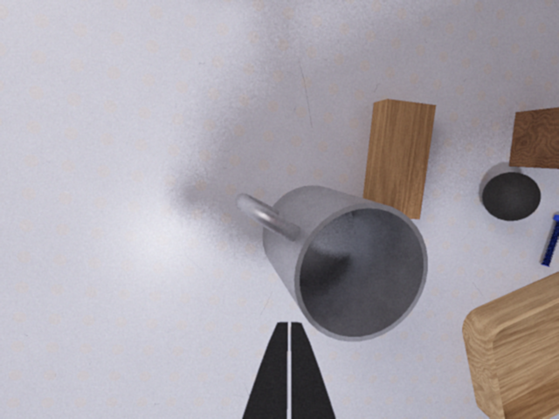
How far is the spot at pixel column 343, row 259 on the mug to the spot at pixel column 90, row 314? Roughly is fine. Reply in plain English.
Close to 8 inches.

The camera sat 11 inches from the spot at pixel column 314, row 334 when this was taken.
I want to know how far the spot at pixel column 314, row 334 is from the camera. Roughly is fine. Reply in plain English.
11 inches from the camera.

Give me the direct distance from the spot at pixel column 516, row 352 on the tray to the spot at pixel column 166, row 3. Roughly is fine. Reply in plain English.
Straight line: 16 inches.

